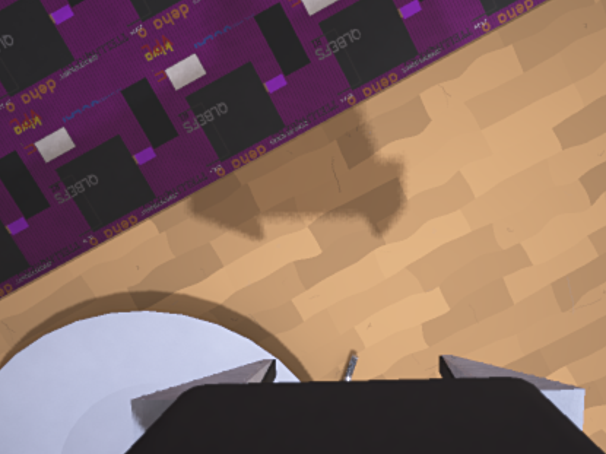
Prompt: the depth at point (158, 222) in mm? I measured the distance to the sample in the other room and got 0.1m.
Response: 246 mm

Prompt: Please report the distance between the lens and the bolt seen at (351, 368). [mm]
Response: 223 mm

